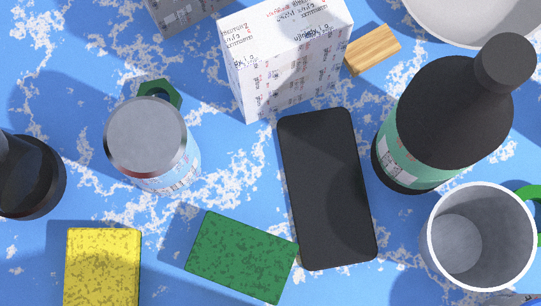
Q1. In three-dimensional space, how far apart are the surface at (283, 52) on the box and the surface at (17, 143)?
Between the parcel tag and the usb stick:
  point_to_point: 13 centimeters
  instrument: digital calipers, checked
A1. 22.4 centimeters

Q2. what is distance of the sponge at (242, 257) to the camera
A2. 65.9 centimeters

